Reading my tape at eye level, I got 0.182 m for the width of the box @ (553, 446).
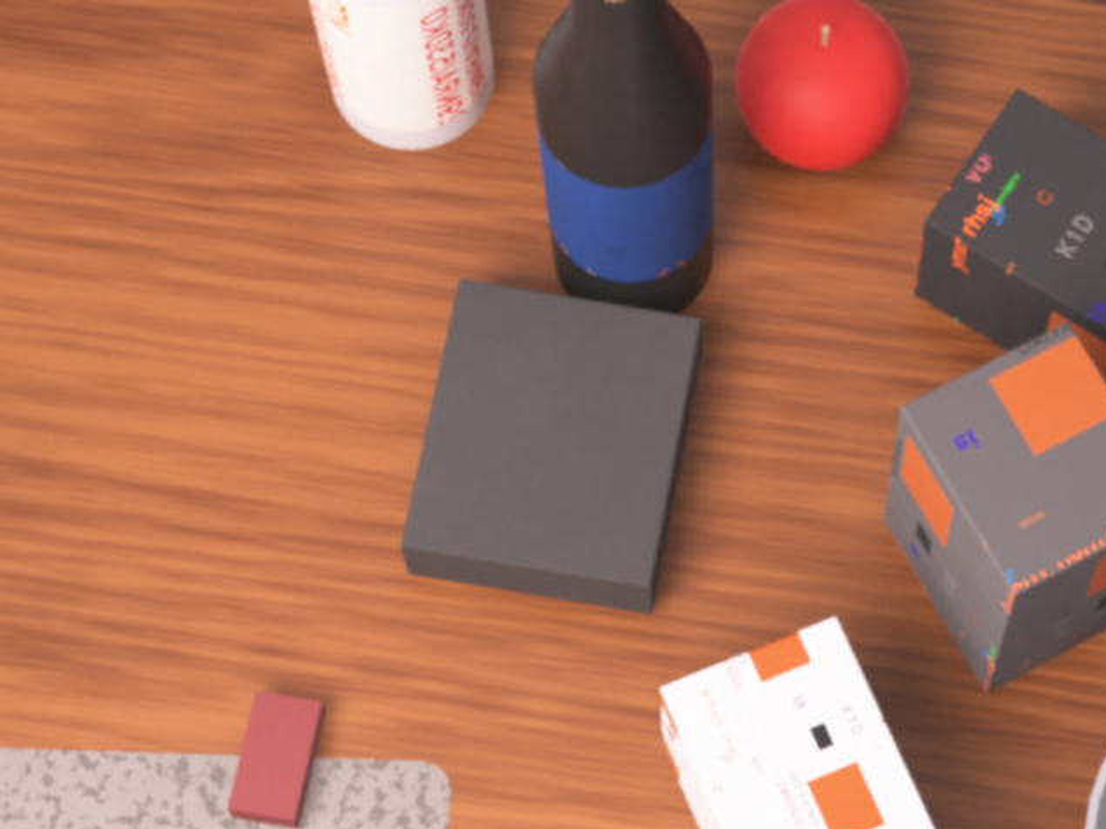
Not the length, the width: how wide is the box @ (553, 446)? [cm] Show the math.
Physical size = 18.2 cm (your figure)
Answer: 18.2 cm
